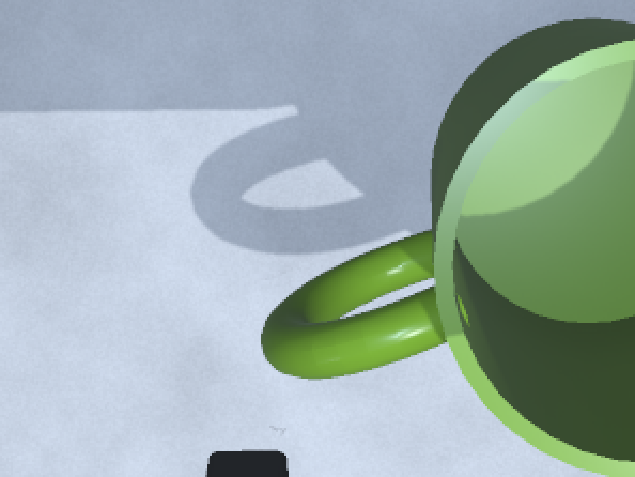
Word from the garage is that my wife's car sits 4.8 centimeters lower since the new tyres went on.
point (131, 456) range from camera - 34.6 centimeters
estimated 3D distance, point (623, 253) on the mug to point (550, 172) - 2.5 centimeters
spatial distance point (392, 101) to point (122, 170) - 6.3 centimeters
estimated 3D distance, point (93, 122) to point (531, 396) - 13.1 centimeters
